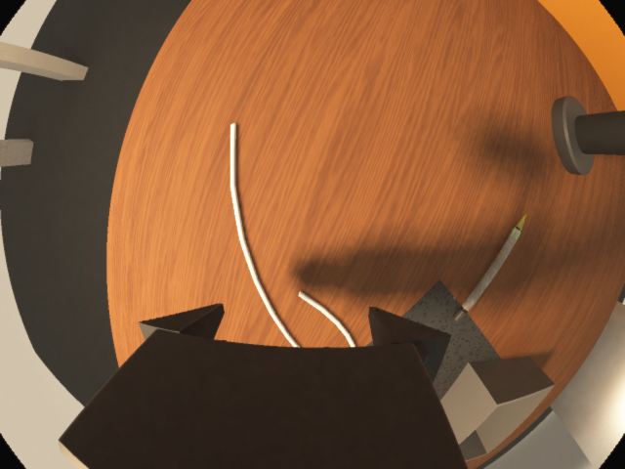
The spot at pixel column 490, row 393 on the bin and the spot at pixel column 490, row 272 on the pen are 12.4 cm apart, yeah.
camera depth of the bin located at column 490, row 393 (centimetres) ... 13.7
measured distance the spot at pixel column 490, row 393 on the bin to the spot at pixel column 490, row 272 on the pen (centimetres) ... 12.4
